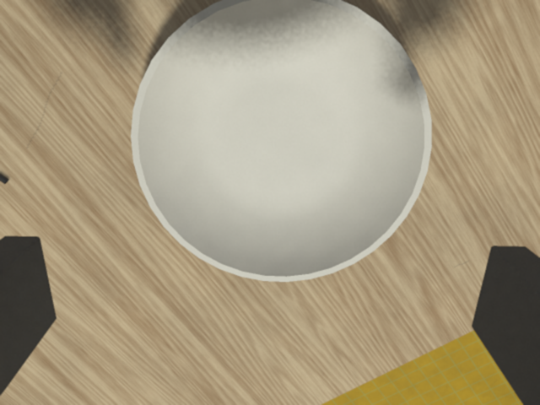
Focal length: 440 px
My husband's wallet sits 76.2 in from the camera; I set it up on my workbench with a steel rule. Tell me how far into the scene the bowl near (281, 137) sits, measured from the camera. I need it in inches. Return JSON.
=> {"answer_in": 8.2}
